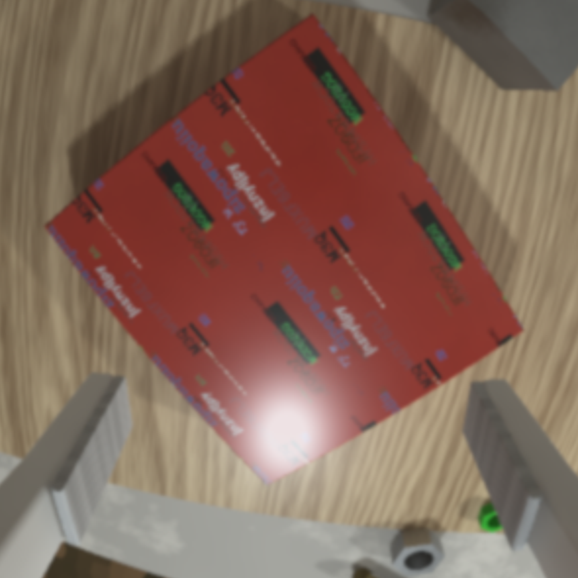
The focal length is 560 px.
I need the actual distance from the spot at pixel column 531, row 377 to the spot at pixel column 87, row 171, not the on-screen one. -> About 23 centimeters.
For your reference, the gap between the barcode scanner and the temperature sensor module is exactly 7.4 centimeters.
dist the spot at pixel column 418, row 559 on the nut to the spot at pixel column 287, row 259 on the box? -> About 20.5 centimeters.
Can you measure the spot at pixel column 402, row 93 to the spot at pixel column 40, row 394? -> About 23.1 centimeters.
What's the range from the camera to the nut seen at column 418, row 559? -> About 29.4 centimeters.
